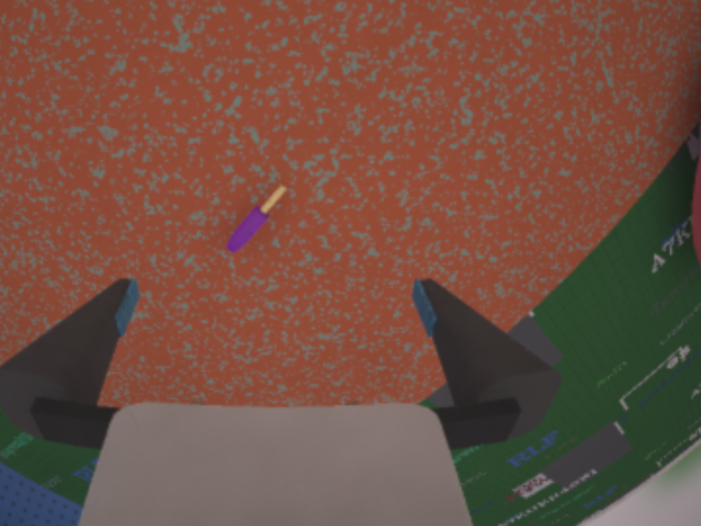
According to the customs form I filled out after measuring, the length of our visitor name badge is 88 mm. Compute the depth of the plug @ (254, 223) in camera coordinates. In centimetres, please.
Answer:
The plug @ (254, 223) sits about 22.5 centimetres away.
